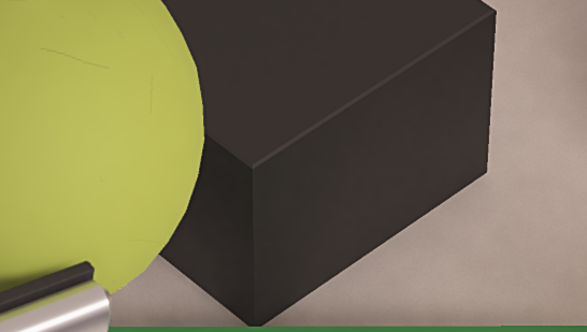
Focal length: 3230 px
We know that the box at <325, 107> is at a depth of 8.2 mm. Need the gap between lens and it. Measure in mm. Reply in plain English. 8.2 mm can't be right. It looks like about 940 mm.
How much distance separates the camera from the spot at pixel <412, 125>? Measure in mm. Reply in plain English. Around 972 mm.
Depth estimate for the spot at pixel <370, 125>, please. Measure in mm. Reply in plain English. The depth is 955 mm.
